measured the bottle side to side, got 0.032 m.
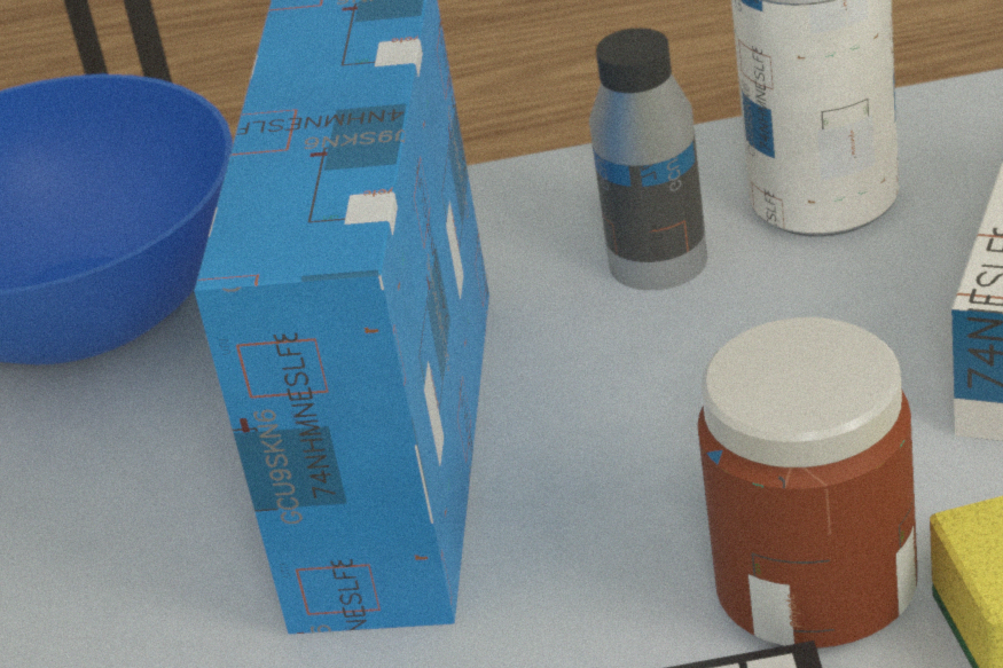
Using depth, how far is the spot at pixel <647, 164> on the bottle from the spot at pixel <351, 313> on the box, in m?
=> 0.176
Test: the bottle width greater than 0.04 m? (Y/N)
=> N
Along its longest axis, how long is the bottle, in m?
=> 0.085
